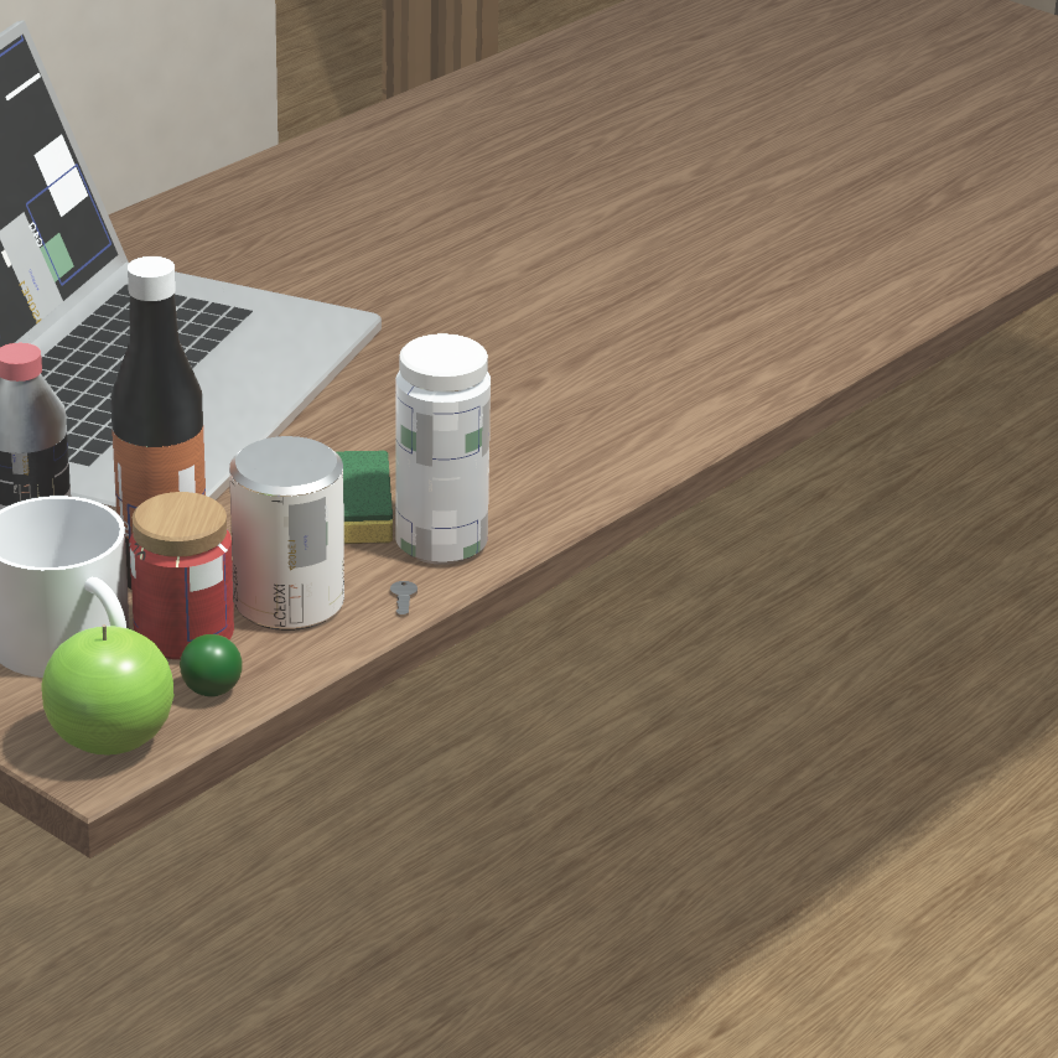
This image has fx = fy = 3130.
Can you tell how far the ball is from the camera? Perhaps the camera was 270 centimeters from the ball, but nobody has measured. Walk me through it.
Actual size ≈ 3.9 cm
Opposite edges: (180, 665), (242, 665)
Apparent size = 242 − 180 = 62 px
Depth = focal length × actual size / apparent size = 3130 × 3.9 / 62 = 196.9 cm
